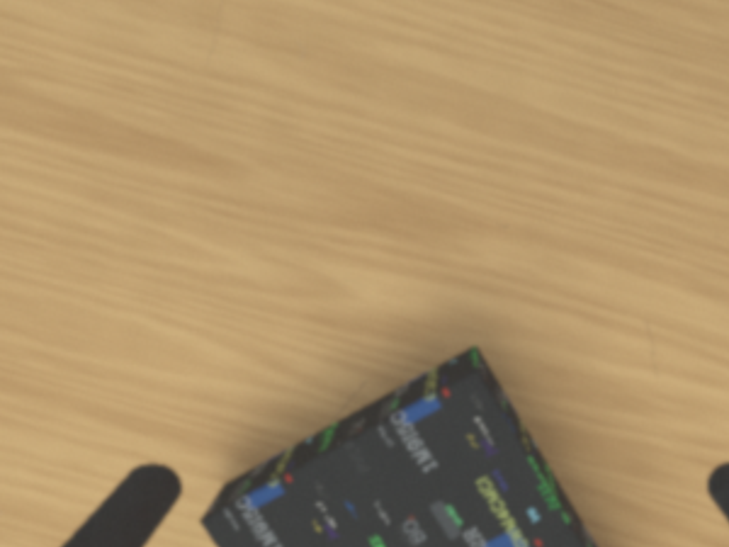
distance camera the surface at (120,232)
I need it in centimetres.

25.1 cm.

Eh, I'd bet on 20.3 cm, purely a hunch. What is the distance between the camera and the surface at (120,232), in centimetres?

25.1 cm.

